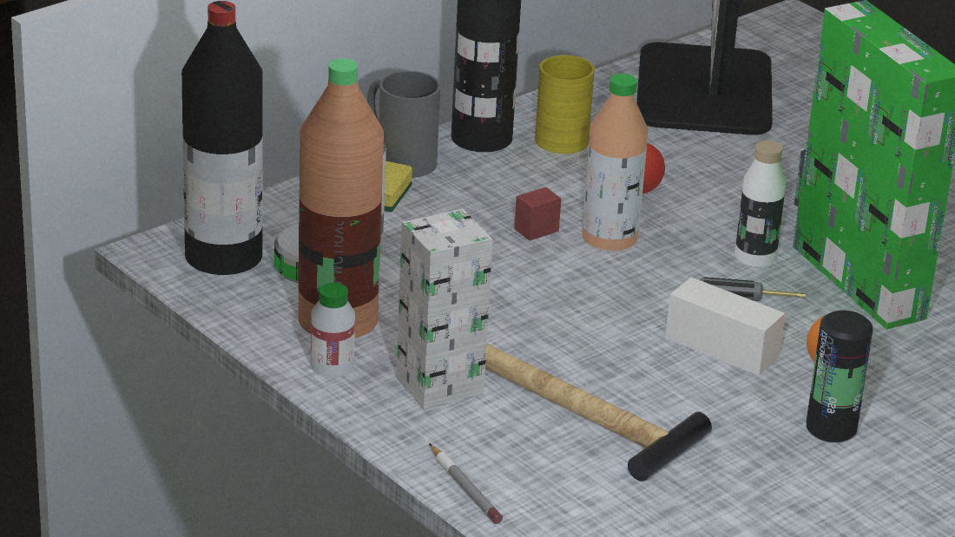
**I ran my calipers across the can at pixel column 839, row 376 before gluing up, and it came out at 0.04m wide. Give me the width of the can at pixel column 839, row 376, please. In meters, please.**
0.04m

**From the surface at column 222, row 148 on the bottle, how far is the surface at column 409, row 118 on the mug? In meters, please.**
0.25m

